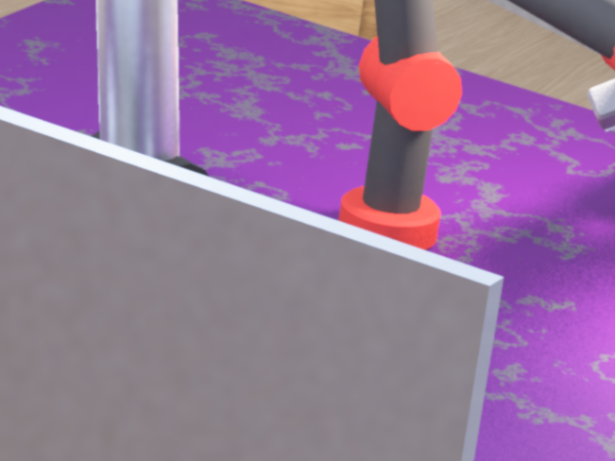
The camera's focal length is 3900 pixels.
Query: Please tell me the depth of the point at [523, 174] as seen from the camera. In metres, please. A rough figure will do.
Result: ~4m
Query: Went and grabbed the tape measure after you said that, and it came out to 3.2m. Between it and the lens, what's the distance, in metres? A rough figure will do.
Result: 3.2m
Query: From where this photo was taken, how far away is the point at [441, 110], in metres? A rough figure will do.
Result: ~3m
